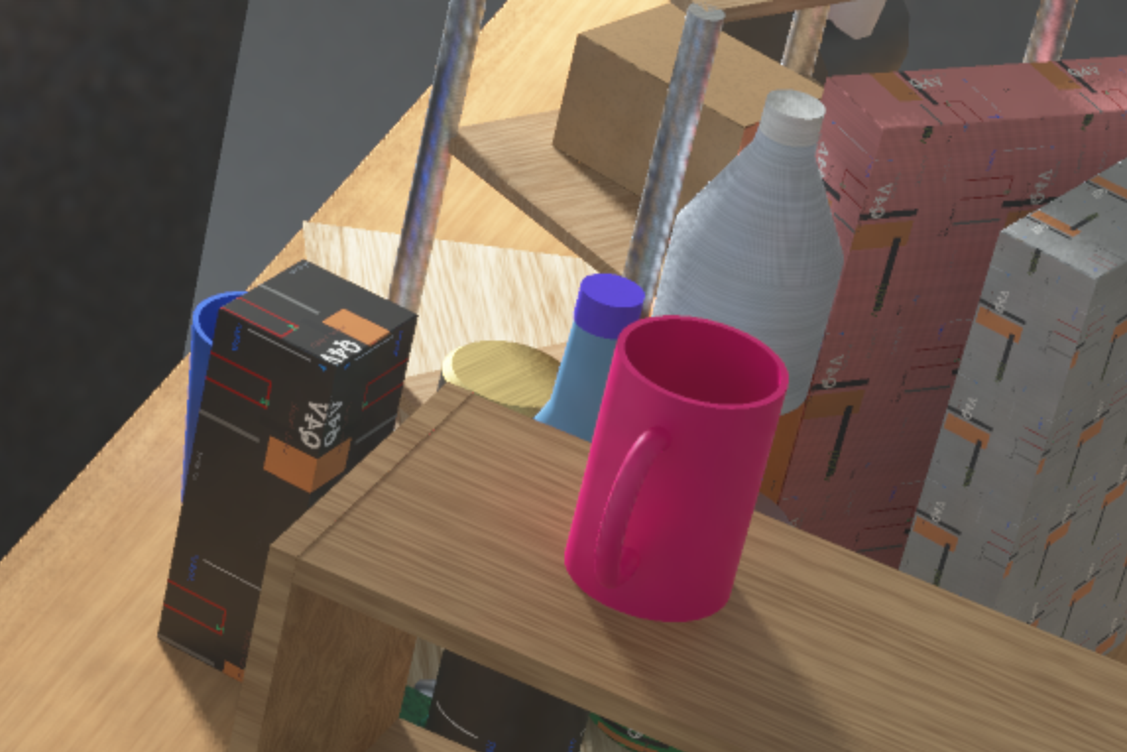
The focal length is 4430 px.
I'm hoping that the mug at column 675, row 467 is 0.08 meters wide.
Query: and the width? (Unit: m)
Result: Approx. 0.07 meters.
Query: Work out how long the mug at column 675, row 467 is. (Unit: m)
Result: Approx. 0.12 meters.
